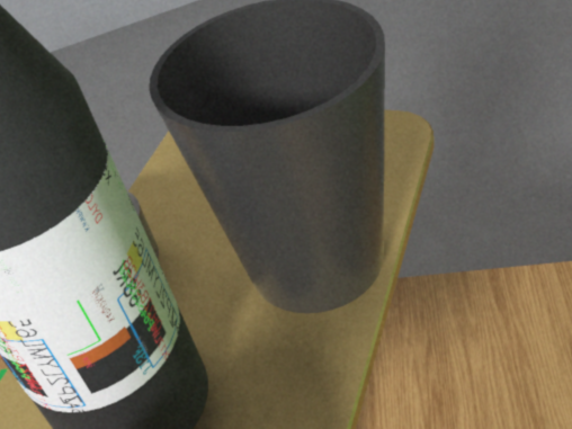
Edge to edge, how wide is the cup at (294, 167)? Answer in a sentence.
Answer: Width-wise, the cup at (294, 167) comes in at 2.8 inches.
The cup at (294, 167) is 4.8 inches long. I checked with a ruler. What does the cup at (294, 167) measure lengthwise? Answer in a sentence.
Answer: Along its longest axis, the cup at (294, 167) measures 4.8 inches.
